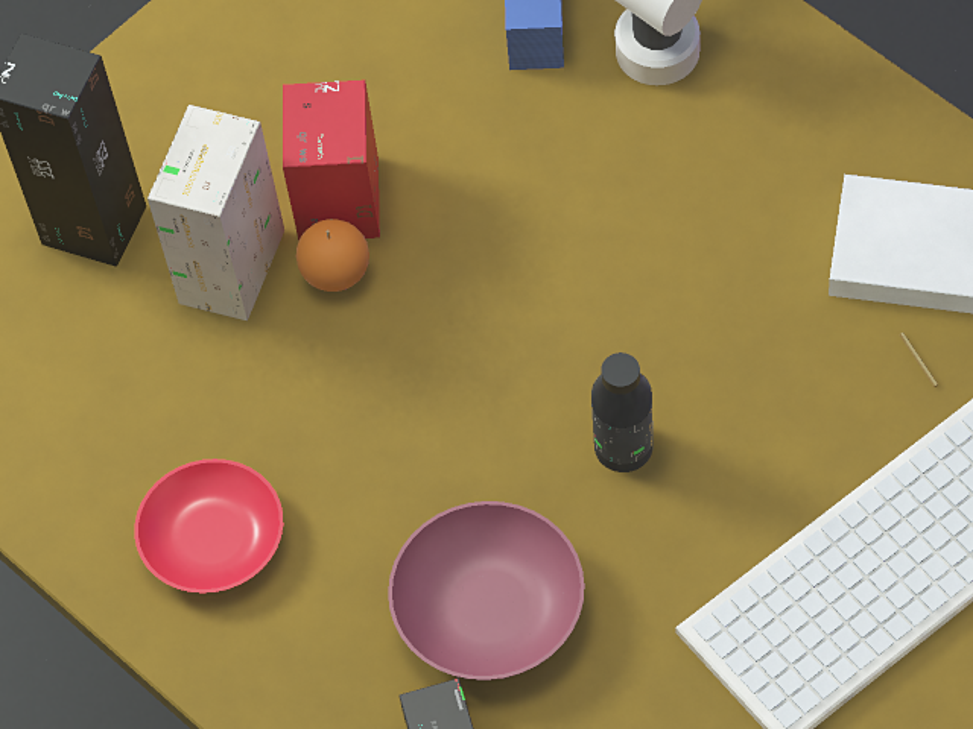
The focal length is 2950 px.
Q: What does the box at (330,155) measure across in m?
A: Looks like 0.08 m.
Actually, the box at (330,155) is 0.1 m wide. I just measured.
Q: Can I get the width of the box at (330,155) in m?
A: I'll go with the given 0.1 m.
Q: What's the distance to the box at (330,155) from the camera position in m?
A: The camera is 3.06 m from the box at (330,155).
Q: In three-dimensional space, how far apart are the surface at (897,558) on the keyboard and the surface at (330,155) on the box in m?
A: Straight line: 0.72 m.
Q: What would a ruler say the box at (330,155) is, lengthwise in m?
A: 0.14 m end to end.
